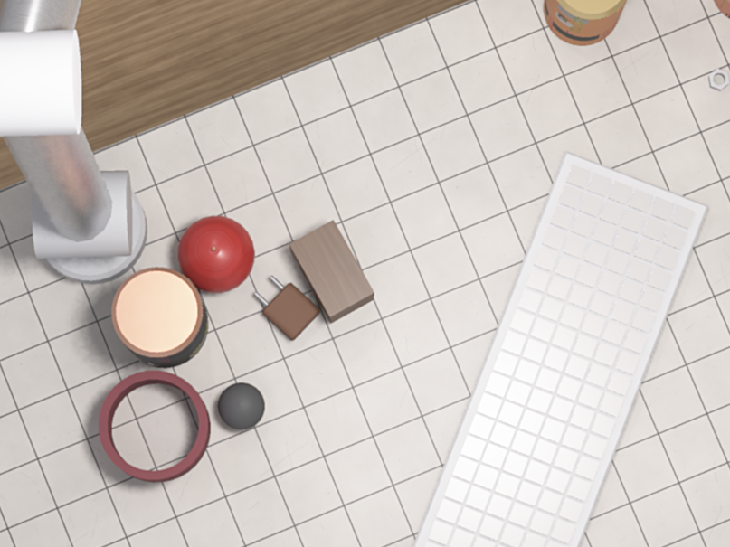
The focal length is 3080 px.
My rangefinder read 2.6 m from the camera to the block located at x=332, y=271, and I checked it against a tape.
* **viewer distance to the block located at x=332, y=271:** 2.6 m
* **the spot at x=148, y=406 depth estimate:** 2.64 m
